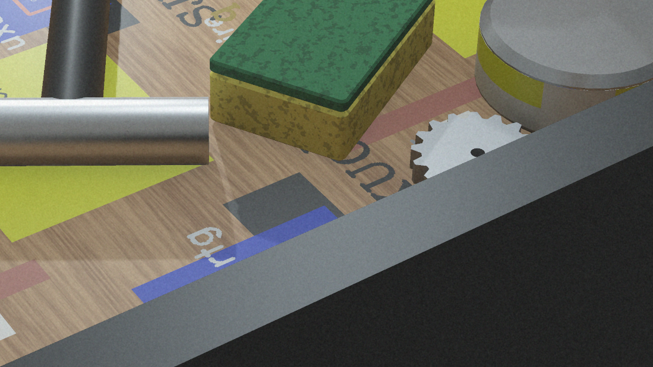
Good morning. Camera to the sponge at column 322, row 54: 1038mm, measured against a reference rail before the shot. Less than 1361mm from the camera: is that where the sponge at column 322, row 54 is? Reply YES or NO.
YES

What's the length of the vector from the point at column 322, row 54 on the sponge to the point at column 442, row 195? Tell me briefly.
It comes to 445mm.

